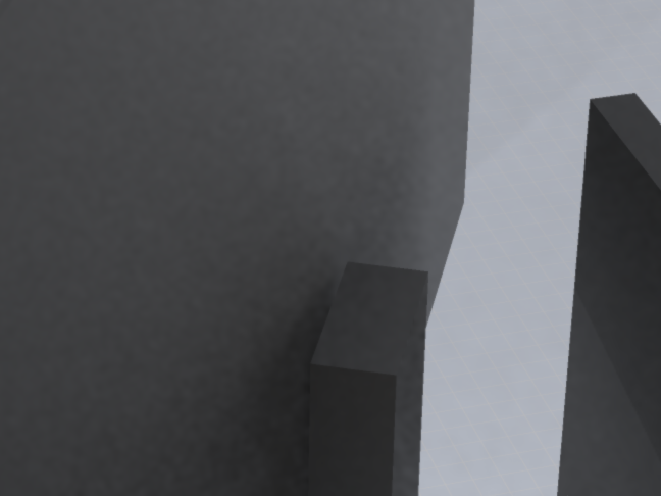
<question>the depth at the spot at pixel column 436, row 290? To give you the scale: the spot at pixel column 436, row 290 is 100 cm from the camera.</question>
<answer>100 cm</answer>
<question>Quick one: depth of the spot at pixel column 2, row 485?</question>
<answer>42.1 cm</answer>
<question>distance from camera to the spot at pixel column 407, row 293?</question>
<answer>74 cm</answer>
